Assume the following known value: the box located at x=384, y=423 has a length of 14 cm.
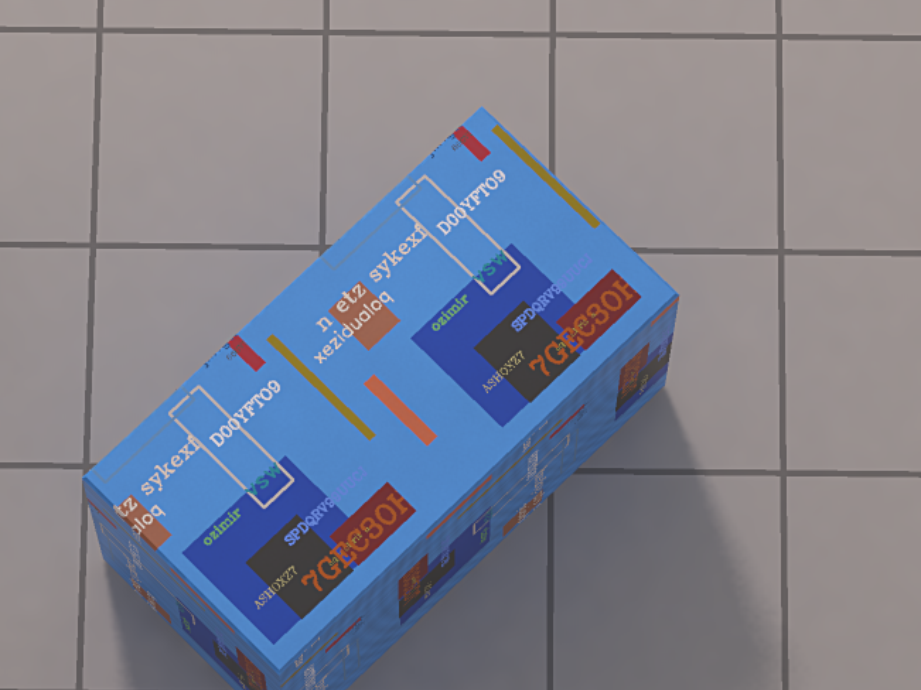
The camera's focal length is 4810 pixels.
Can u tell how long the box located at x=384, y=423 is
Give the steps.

Actual size ≈ 14.0 cm (given)
So the length is 14.0 cm.
